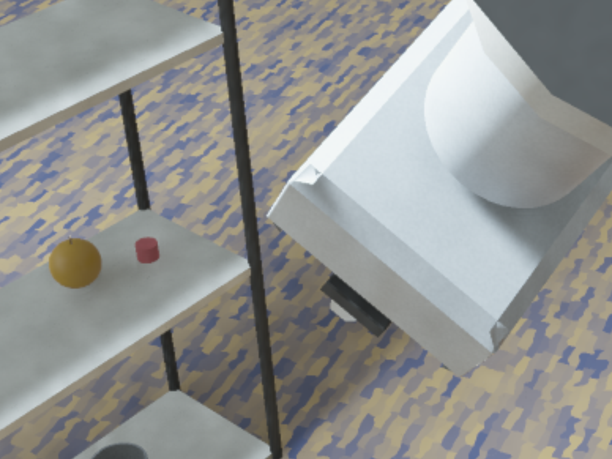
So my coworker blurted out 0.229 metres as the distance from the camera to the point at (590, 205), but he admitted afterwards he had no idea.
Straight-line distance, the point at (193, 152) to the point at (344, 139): 2.127 metres.
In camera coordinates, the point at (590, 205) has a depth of 0.293 metres.
